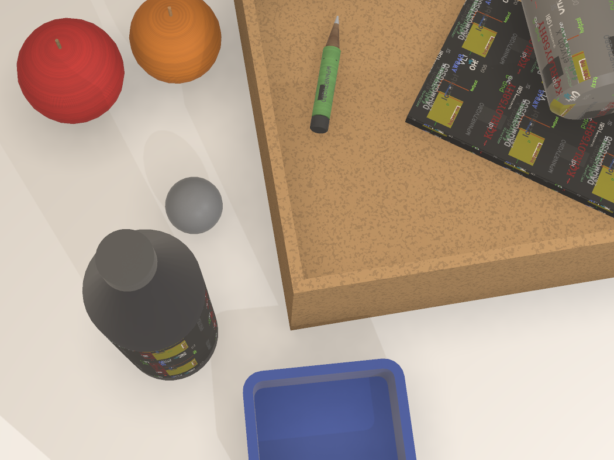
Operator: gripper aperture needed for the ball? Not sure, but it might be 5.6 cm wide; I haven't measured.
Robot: roughly 4.1 cm
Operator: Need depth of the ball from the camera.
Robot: That's 63.3 cm.
